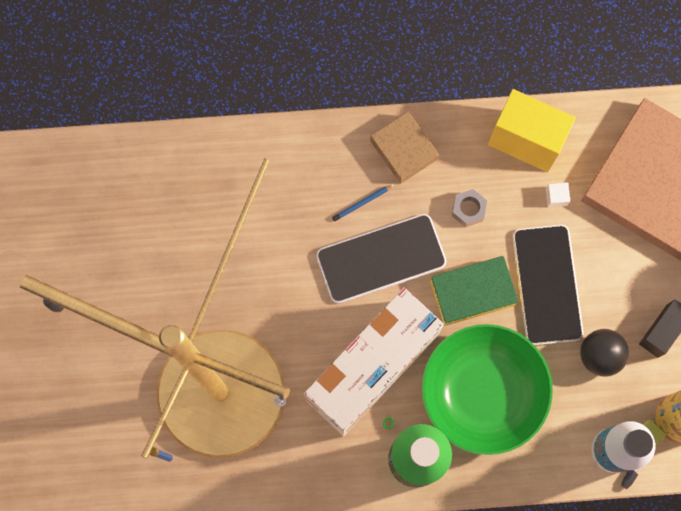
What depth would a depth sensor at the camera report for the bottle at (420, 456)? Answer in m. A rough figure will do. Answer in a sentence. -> The depth at the bottle at (420, 456) is 1.4 meters.
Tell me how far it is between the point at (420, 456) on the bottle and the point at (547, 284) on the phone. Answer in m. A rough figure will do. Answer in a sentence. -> As the crow flies, the point at (420, 456) on the bottle to the point at (547, 284) on the phone is 0.3 meters.
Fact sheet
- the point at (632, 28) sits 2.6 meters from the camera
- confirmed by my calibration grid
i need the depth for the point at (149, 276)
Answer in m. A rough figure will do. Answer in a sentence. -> The point at (149, 276) is at a depth of 1.6 meters.
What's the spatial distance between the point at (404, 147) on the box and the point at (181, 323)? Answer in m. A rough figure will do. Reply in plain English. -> Straight-line distance, the point at (404, 147) on the box to the point at (181, 323): 0.3 meters.
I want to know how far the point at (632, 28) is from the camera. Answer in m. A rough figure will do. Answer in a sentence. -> Along the camera's viewing axis, the point at (632, 28) is 2.6 meters out.
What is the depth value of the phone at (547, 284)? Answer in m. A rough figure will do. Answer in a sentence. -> The phone at (547, 284) sits 1.6 meters from the camera.
